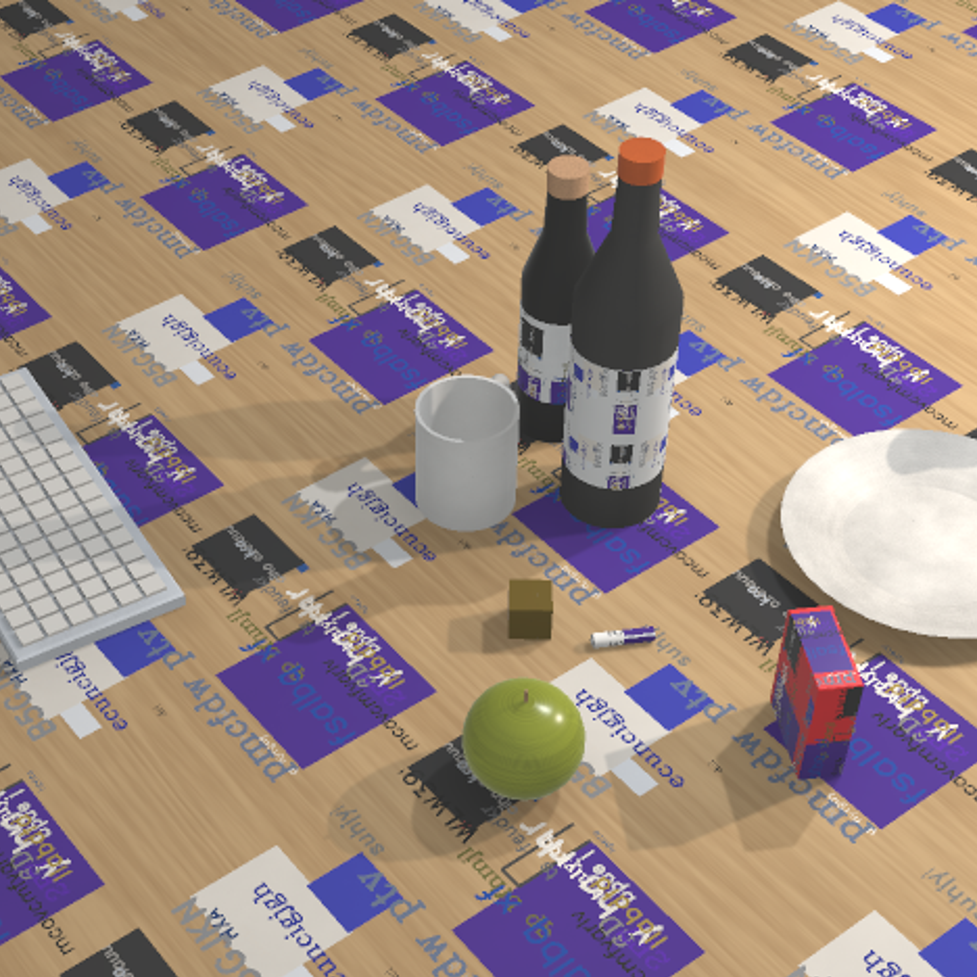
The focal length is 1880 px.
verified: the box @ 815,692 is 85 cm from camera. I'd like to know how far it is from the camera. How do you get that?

Distance from the camera ≈ 85.0 cm (given)
There's nothing to calculate: the depth is 85.0 cm.
